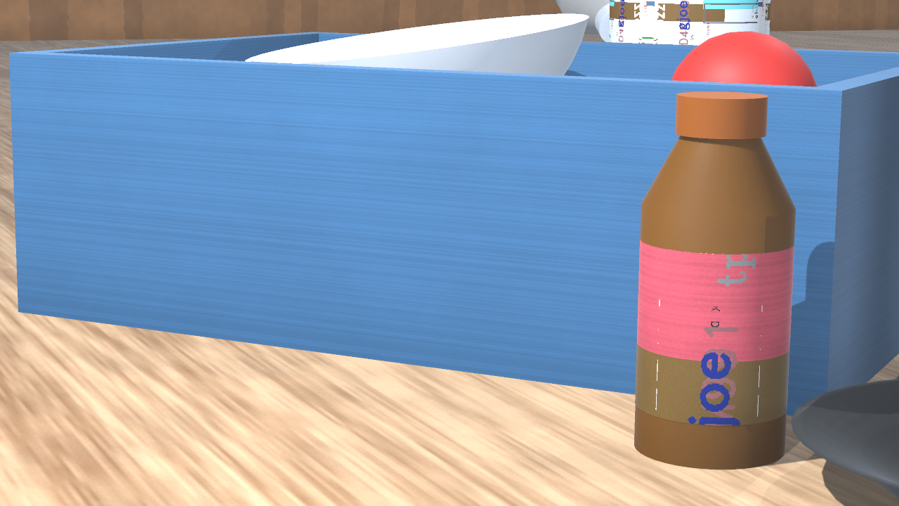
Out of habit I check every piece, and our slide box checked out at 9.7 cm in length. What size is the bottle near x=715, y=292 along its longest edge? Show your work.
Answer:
Distance from the camera ≈ 55.4 cm
Endpoints: (708, 469), (722, 91)
Size in the image = √((722 − 708)² + (469 − 91)²) = 378 px
Focal length ≈ 1690 px
True size = distance from the camera × size in the image ÷ focal length = 55.4 × 378 ÷ 1690 = 12.4 cm
